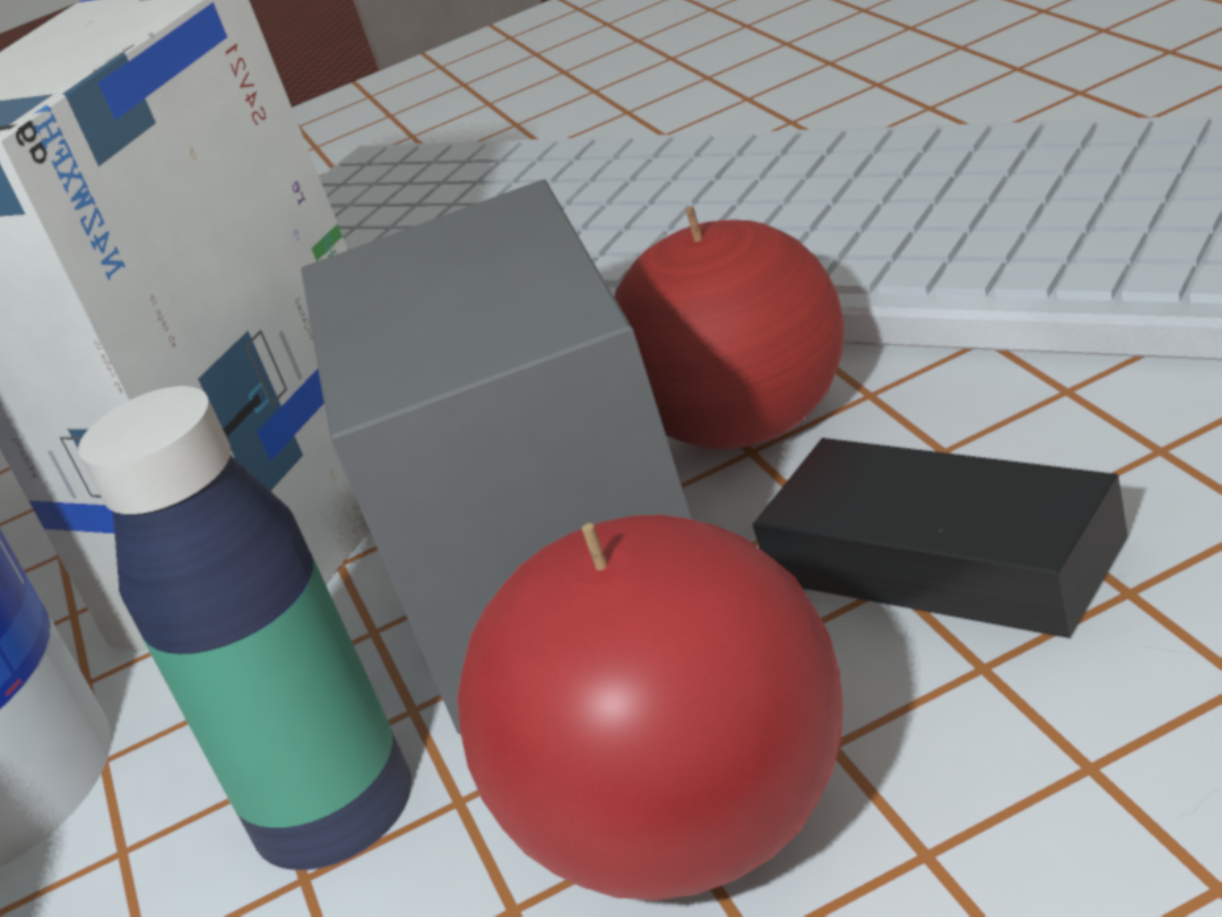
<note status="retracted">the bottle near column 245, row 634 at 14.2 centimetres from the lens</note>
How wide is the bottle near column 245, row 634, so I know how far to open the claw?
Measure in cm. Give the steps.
Distance from the camera ≈ 38.7 cm
Opposite edges: (159, 669), (326, 586)
Span in pixels = √((326 - 159)² + (669 - 586)²) = 186 px
Focal length ≈ 1690 px
Real span = distance from the camera × span in pixels / focal length = 38.7 × 186 / 1690 = 4.3 cm
